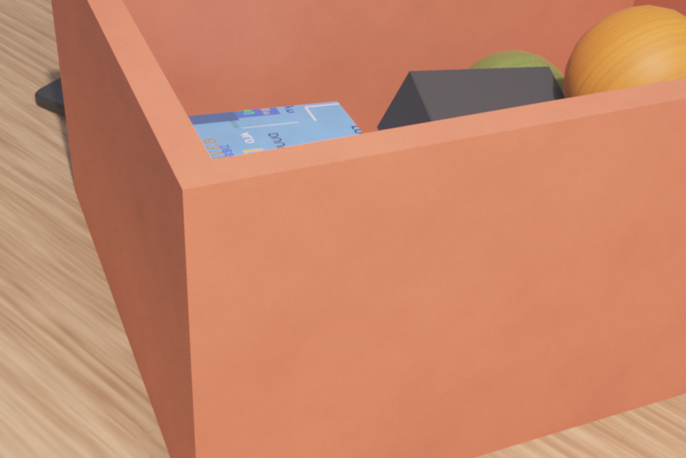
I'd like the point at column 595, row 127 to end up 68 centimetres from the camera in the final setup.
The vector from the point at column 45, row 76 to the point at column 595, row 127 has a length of 46 centimetres.
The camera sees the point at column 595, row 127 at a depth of 36 centimetres.
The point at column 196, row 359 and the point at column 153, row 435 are 12 centimetres apart.
